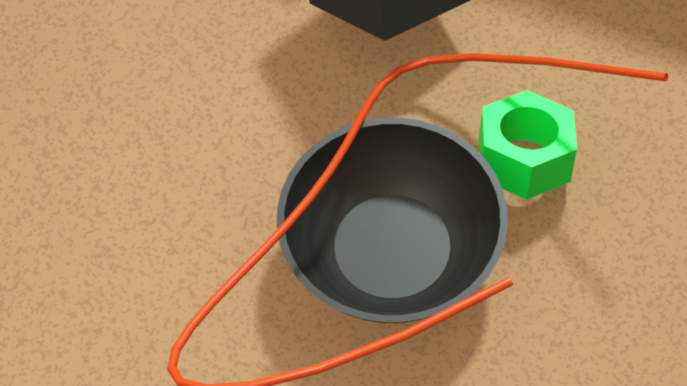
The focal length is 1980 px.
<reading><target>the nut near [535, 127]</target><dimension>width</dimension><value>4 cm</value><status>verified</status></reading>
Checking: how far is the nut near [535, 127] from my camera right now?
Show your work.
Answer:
True size = 4.0 cm, as given
Edge pixels: (486, 160), (574, 126)
Size in the image = √((574 - 486)² + (160 - 126)²) = 94 px
Distance = focal length × true size / size in the image = 1980 × 4.0 / 94 = 84.3 cm
